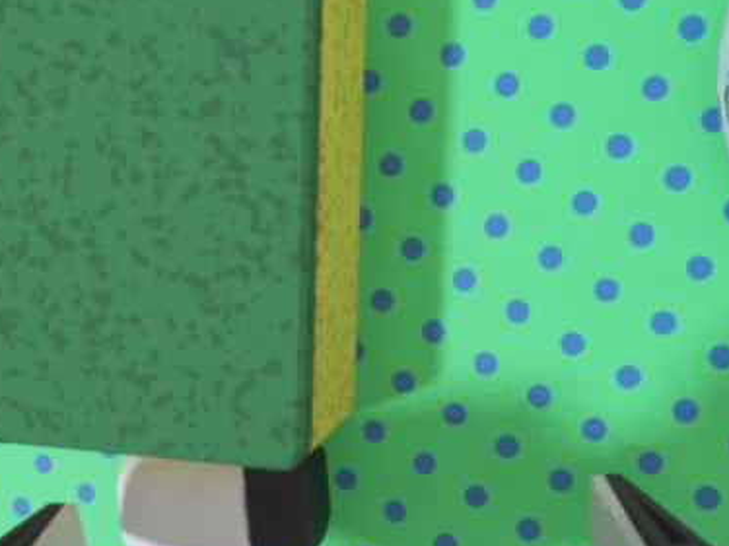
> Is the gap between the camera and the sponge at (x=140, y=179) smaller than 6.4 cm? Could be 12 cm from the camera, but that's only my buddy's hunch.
Nope.
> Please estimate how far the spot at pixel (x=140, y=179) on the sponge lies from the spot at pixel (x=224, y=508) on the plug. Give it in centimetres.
Around 5.9 cm.
